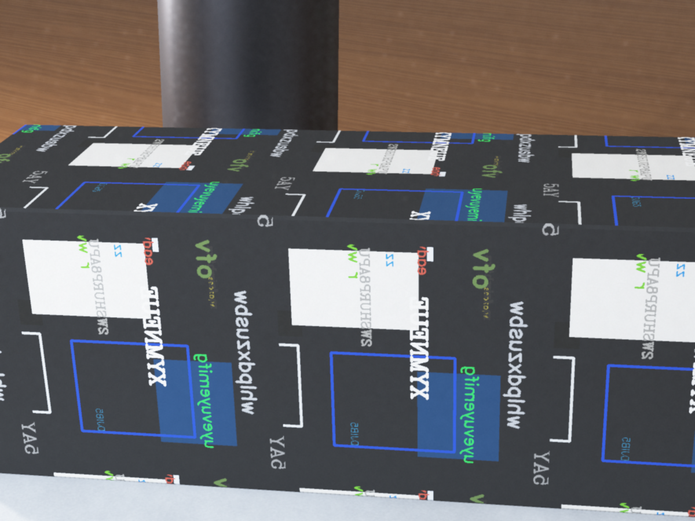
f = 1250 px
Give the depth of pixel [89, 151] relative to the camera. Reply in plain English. In camera coordinates, pixel [89, 151] has a depth of 35.1 centimetres.
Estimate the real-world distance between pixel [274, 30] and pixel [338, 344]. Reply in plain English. A straight line from pixel [274, 30] to pixel [338, 344] would be 22 centimetres long.
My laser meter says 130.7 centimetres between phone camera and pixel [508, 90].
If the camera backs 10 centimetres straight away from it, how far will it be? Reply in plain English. Going by the figure you gave, it's 140.7 centimetres.
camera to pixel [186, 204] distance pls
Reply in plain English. Pixel [186, 204] is at a depth of 30.9 centimetres.
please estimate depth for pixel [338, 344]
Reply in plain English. The camera sees pixel [338, 344] at a depth of 30.9 centimetres.
